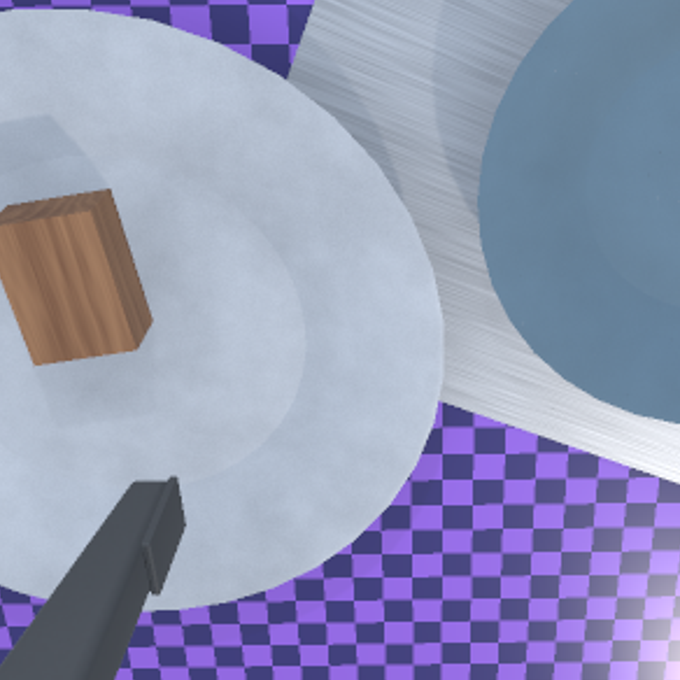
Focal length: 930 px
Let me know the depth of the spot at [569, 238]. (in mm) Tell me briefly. Looks like 349 mm.
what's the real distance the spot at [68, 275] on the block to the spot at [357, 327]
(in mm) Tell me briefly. Around 109 mm.
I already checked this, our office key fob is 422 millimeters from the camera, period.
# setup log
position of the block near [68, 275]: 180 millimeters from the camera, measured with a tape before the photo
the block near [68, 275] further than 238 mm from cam No.
